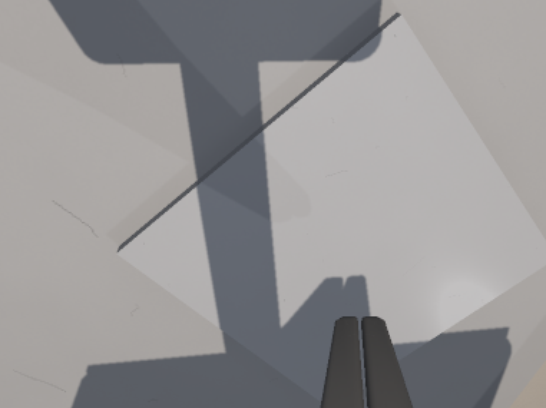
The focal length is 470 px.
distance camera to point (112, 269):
134 mm.
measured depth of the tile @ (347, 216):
126 mm.
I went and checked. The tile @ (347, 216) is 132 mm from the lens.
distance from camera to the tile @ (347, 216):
132 mm.
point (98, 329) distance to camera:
150 mm.
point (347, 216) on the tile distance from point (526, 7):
70 mm.
